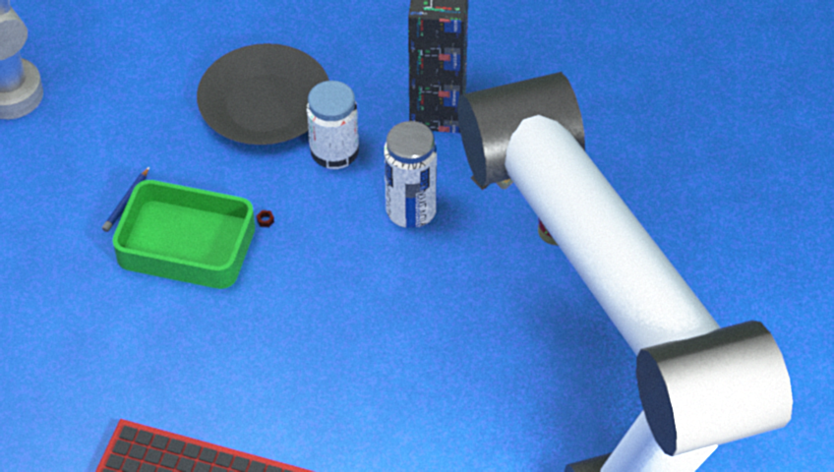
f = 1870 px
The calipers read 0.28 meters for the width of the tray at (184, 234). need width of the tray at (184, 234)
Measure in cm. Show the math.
Physical size = 28.0 cm (from the question)
No estimate is needed, so the answer is 28.0 cm.
